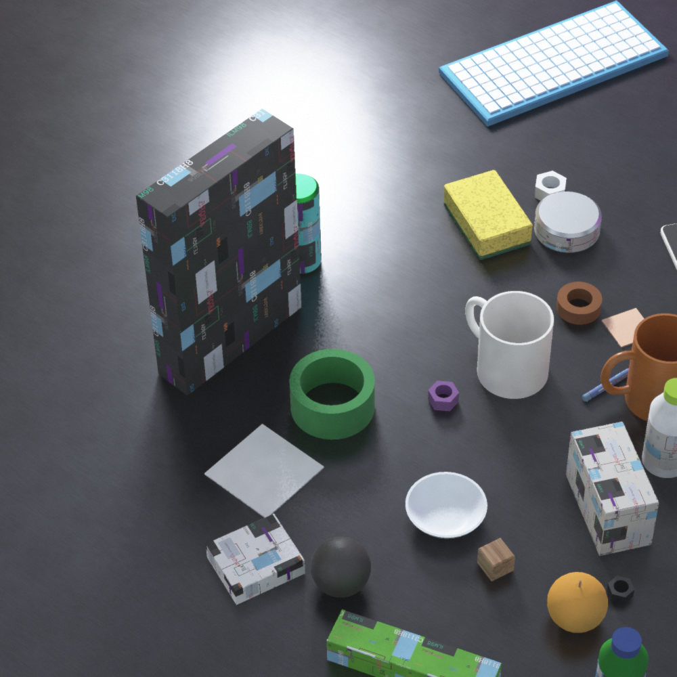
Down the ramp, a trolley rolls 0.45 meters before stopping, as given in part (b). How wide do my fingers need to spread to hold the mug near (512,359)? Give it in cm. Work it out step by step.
Distance from the camera ≈ 229.5 cm
Edge pixels: (478, 350), (551, 339)
Size in the image = sqrt((551 - 478)^2 + (350 - 339)^2) = 74 px
Focal length ≈ 1940 px
True size = distance from the camera * size in the image / focal length = 229.5 * 74 / 1940 = 8.8 cm
